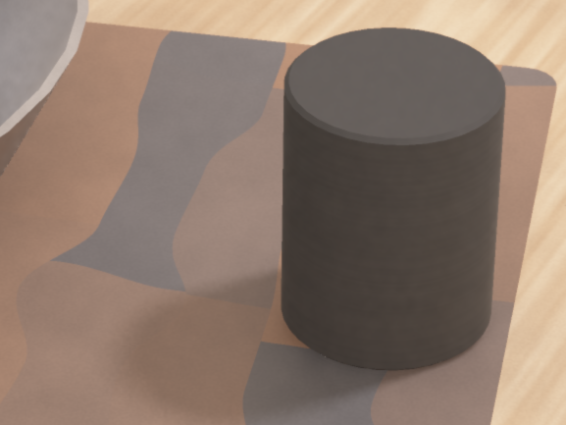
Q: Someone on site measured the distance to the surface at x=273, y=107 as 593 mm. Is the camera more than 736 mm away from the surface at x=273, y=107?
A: Nope
